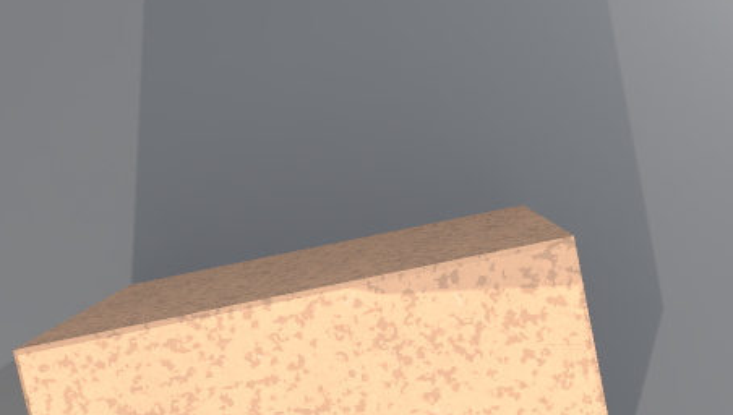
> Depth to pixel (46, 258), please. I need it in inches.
9 inches
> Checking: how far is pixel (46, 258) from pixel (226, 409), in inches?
3.3 inches
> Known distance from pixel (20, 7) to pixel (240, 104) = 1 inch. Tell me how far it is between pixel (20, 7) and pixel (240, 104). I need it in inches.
1 inch
